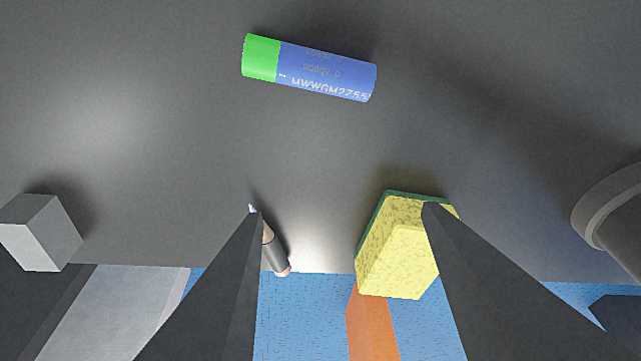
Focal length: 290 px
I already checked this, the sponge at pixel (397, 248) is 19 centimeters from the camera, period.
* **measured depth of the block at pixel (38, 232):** 19 centimeters
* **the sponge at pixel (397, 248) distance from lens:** 19 centimeters
